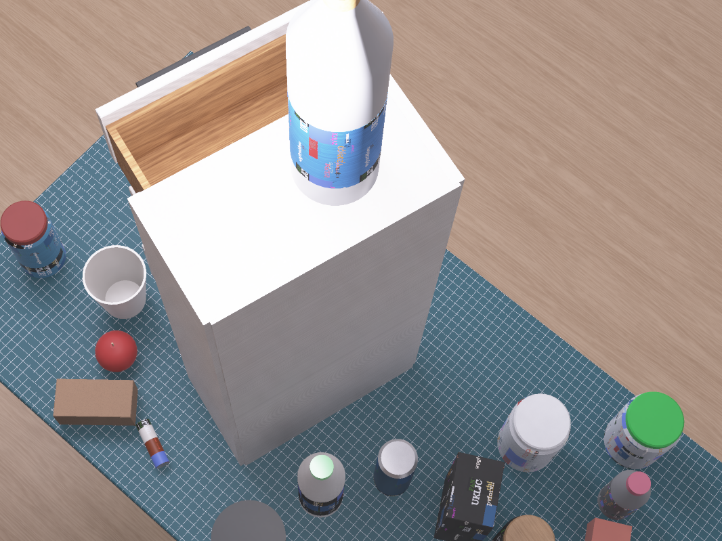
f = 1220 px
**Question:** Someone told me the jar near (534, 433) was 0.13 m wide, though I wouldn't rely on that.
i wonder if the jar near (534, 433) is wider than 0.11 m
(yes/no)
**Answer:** No

